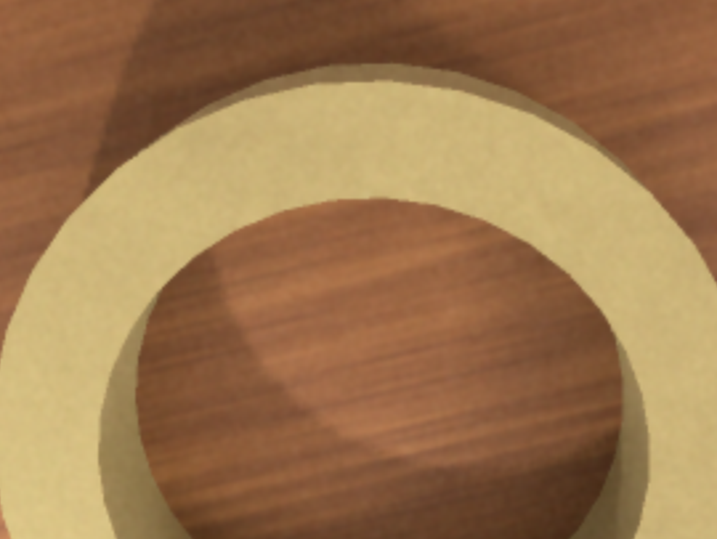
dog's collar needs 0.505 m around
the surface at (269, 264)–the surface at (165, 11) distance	0.038 m
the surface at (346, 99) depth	0.158 m
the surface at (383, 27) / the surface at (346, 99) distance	0.025 m
